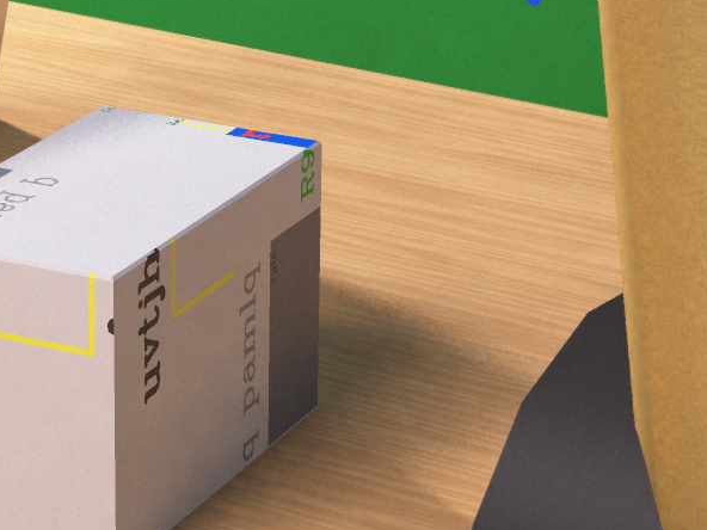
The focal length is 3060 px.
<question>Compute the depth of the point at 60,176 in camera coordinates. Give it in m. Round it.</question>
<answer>0.75 m</answer>
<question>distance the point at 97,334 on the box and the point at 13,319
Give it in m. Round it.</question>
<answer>0.02 m</answer>
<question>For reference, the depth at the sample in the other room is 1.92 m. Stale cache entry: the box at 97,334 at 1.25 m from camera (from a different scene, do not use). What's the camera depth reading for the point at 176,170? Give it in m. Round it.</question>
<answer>0.76 m</answer>
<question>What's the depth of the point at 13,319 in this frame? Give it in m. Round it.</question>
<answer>0.7 m</answer>
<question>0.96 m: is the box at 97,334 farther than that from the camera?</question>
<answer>No</answer>
